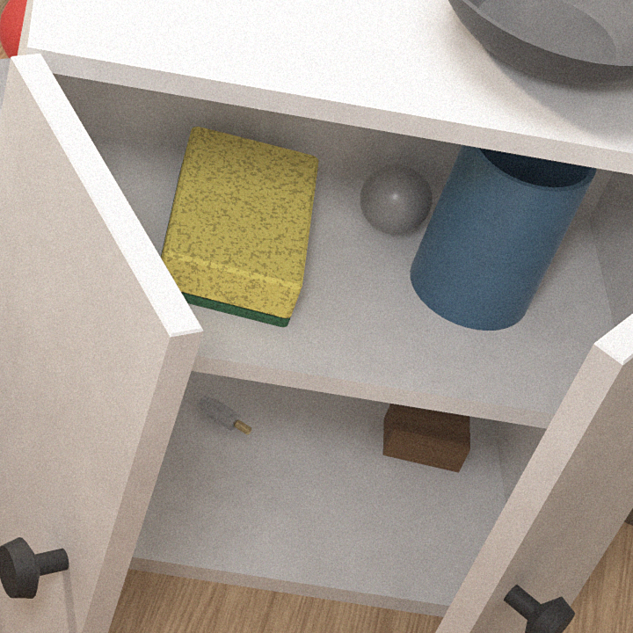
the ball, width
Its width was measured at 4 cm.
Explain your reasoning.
Physical size ≈ 4.0 cm (given)
There's nothing to calculate: the width is 4.0 cm.
